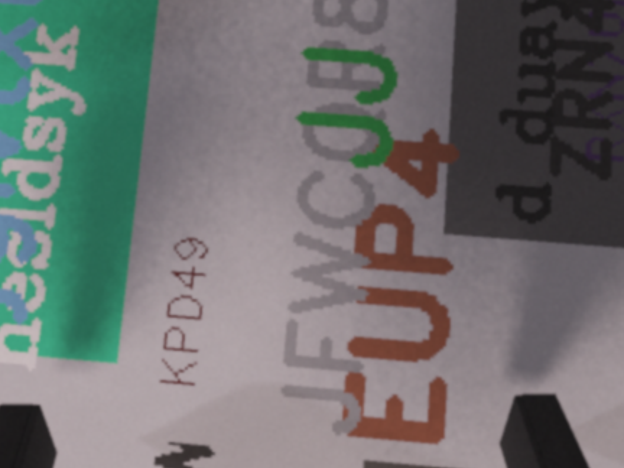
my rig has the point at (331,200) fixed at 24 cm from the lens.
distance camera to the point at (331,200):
24 cm
